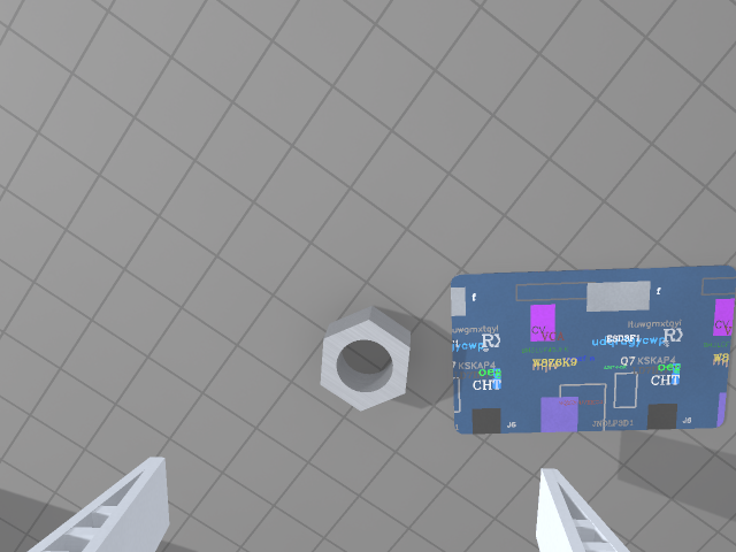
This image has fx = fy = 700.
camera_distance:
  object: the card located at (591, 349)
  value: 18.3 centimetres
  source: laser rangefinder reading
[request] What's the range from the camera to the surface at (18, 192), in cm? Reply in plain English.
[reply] The camera is 18.4 centimetres from the surface at (18, 192).
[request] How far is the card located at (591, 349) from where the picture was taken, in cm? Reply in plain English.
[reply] That's 18.3 centimetres.
